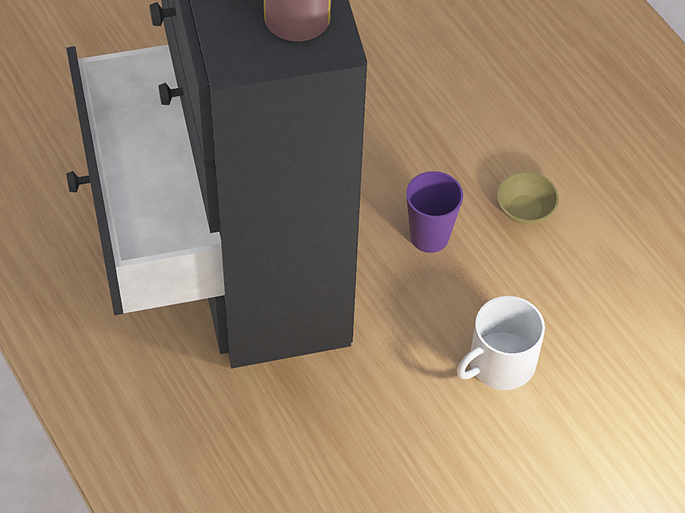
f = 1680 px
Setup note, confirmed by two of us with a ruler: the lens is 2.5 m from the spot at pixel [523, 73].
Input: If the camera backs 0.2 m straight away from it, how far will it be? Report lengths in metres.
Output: 2.7 m.
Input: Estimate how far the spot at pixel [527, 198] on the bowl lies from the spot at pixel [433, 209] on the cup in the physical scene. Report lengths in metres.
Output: Approx. 0.14 m.
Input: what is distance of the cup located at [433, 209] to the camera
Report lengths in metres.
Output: Approx. 2.33 m.
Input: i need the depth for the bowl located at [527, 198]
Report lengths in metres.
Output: Approx. 2.37 m.
